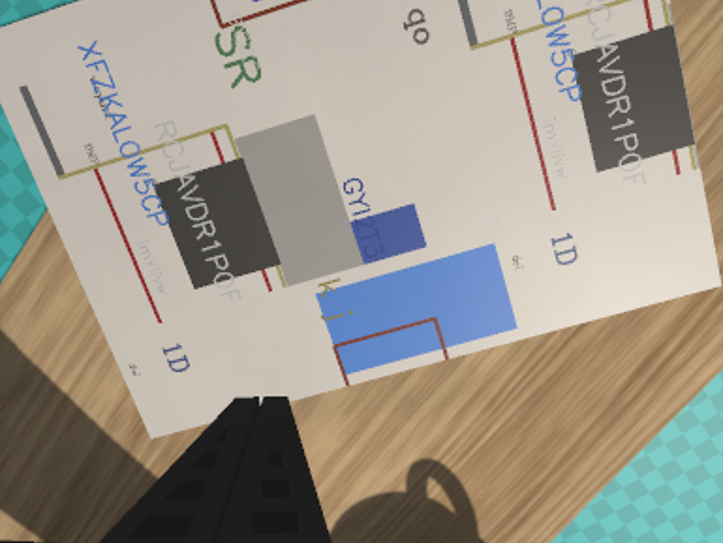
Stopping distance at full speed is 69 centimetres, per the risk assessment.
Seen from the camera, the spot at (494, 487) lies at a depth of 43.6 centimetres.
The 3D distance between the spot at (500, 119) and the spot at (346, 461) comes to 19.2 centimetres.
